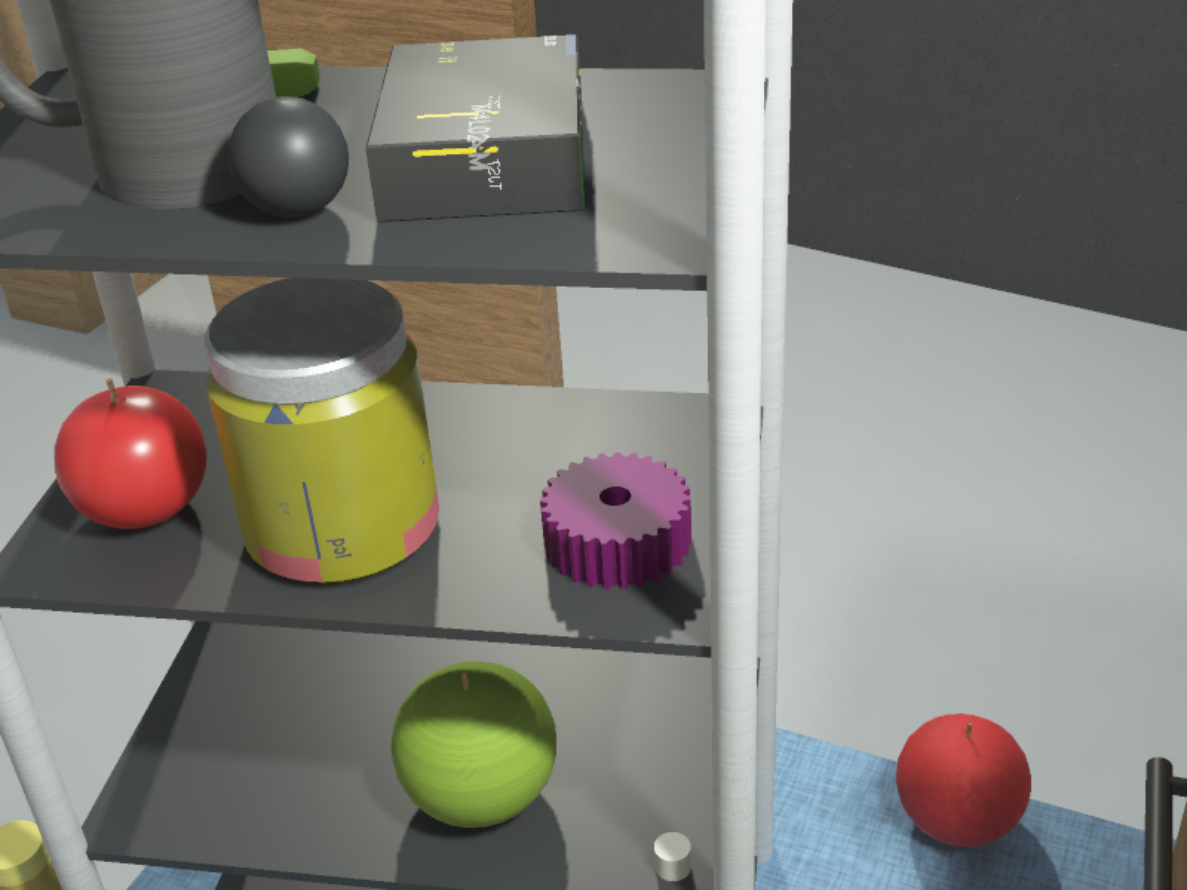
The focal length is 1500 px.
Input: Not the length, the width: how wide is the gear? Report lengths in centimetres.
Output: 5.8 centimetres
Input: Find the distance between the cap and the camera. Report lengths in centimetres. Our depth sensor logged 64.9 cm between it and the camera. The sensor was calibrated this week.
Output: 64.9 centimetres
